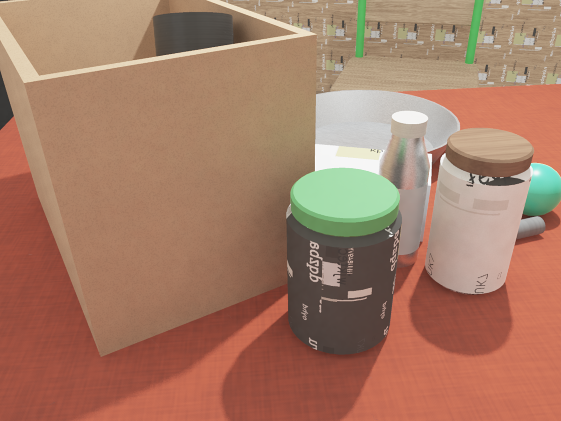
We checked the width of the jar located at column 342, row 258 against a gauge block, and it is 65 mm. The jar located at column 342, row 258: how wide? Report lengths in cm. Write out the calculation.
True size = 6.5 cm (your figure)
Answer: 6.5 cm
